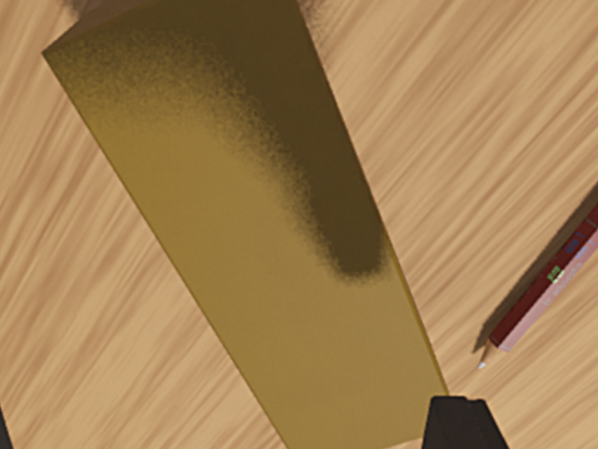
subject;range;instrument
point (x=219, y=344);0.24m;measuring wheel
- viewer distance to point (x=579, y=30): 0.19m.
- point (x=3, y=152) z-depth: 0.19m.
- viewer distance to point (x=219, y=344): 0.24m.
